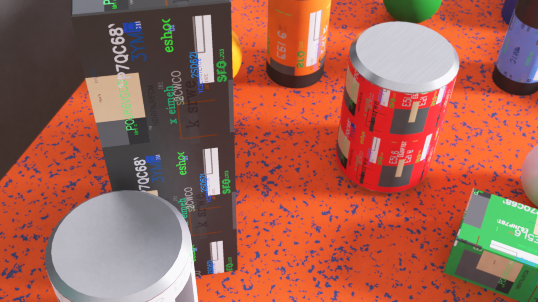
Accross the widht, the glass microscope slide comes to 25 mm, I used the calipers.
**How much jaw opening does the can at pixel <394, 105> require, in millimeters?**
About 72 mm across.

